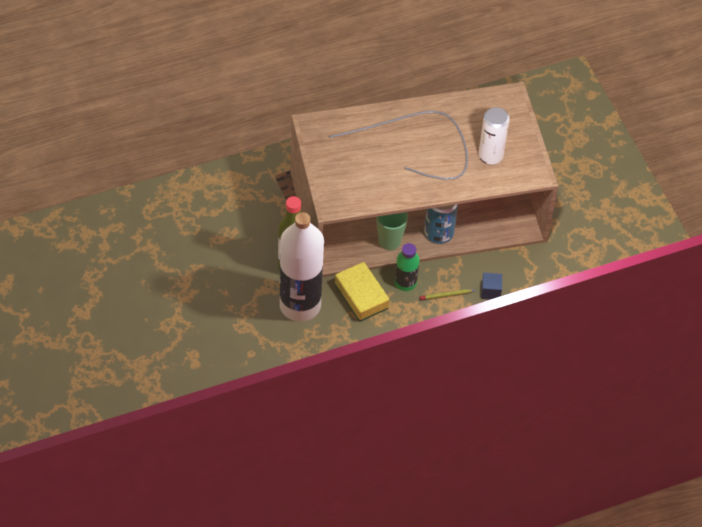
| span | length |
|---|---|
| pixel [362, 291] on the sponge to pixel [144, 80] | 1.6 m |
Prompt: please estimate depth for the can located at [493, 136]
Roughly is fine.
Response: about 4.9 m

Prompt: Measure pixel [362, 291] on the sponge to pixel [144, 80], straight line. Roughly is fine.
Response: 1.6 m

